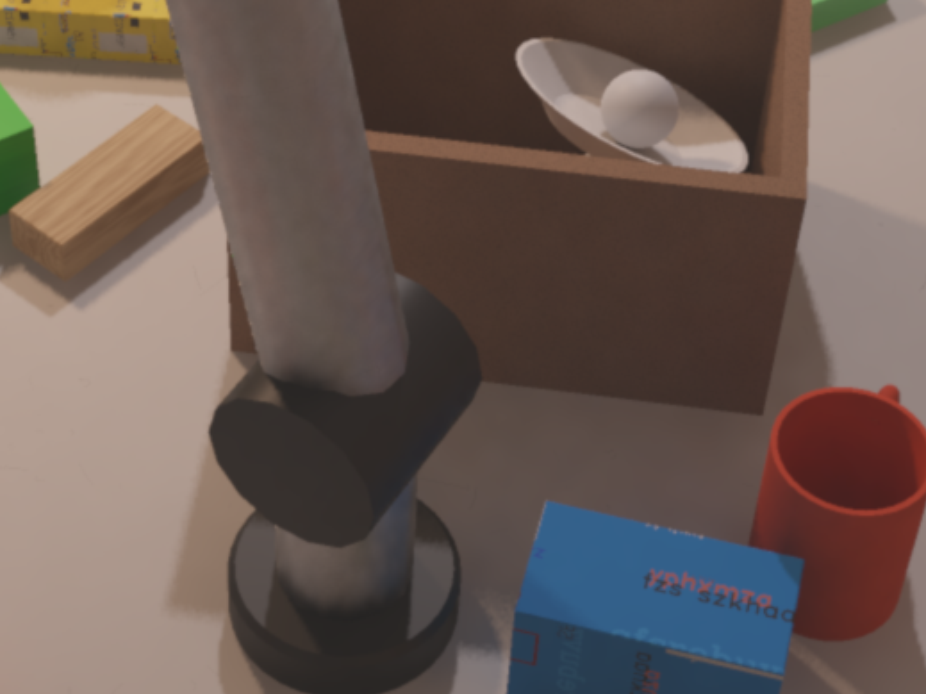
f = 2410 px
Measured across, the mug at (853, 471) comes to 7.8 cm.
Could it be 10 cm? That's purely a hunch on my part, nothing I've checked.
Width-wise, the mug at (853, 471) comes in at 7.8 cm.
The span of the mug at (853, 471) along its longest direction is 12.7 cm.
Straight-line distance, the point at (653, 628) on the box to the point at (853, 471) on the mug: 17 cm.
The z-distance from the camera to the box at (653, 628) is 114.8 cm.
